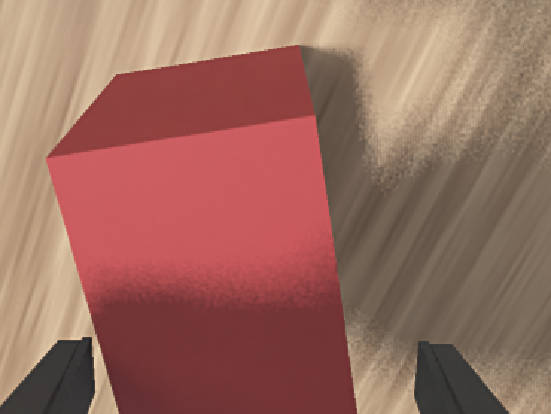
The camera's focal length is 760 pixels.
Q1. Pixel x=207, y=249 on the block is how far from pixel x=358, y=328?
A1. approximately 9.1 cm

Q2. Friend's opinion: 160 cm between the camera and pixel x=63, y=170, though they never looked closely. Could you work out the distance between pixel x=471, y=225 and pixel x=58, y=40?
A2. approximately 11.4 cm

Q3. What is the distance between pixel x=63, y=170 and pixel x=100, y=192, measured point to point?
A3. approximately 0.7 cm

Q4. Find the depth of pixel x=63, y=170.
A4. approximately 12.5 cm

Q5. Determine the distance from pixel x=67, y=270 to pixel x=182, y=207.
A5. approximately 8.7 cm

